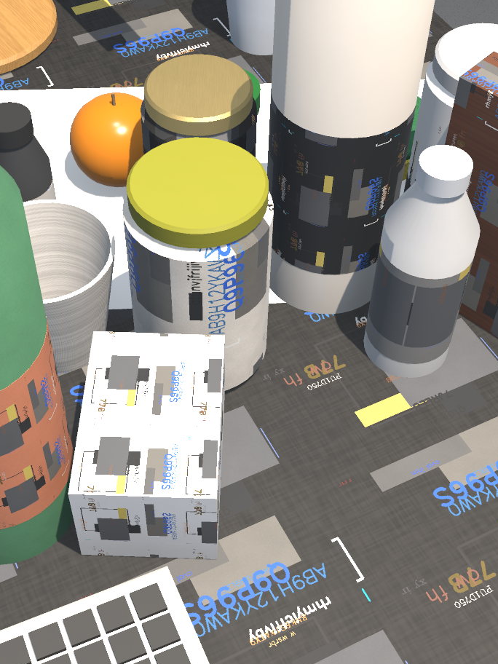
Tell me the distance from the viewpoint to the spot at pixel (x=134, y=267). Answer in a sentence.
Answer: The depth of the spot at pixel (x=134, y=267) is 23.4 inches.
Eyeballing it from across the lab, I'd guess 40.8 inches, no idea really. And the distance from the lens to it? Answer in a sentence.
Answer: The camera is separated from the spot at pixel (x=134, y=267) by 23.4 inches.
